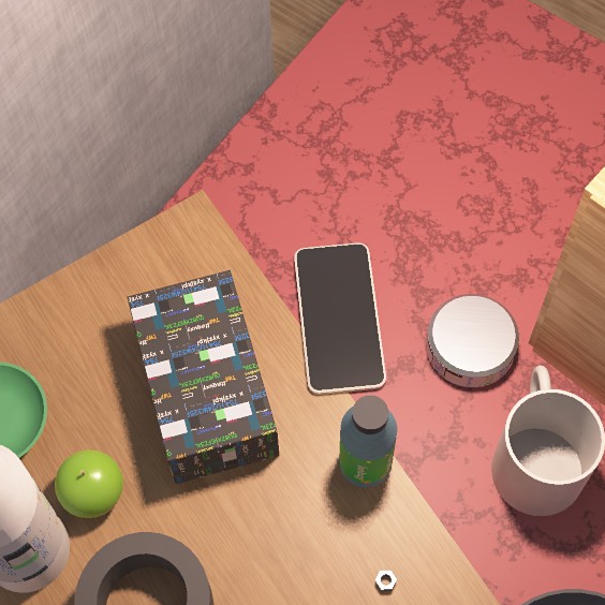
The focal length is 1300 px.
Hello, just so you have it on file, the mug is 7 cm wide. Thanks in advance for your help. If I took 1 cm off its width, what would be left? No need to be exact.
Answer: 6 cm.
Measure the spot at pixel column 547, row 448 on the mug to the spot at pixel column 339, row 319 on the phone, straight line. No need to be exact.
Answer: 18 cm.
